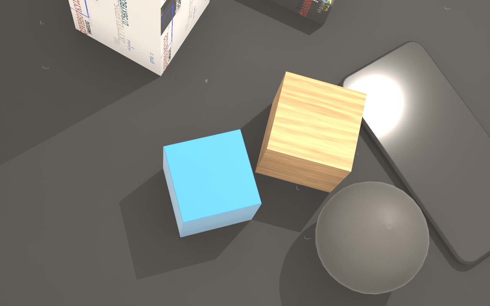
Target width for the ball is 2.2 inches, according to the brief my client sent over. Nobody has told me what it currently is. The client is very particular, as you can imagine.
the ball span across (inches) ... 2.5
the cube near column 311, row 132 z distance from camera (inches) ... 15.5
